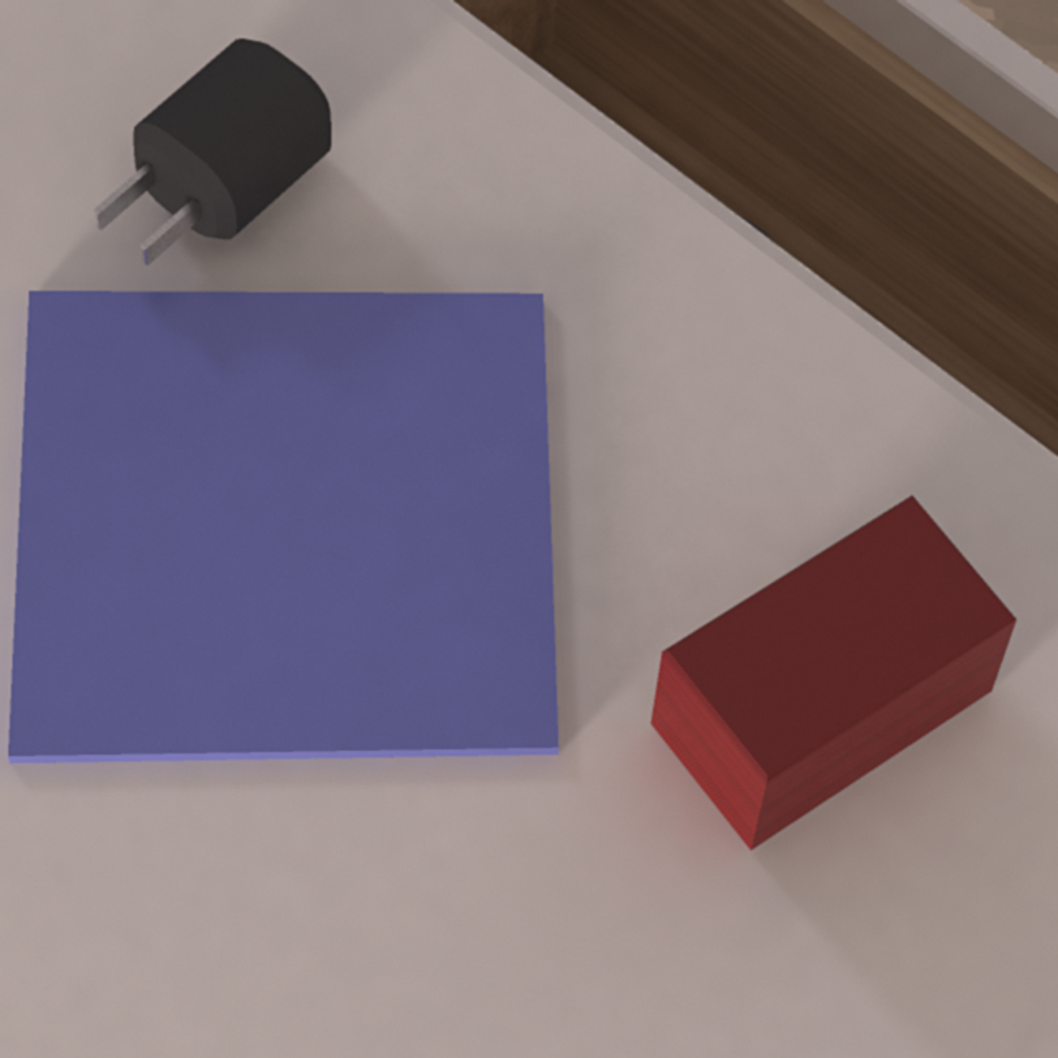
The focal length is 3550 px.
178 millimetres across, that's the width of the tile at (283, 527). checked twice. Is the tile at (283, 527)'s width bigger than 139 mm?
Yes

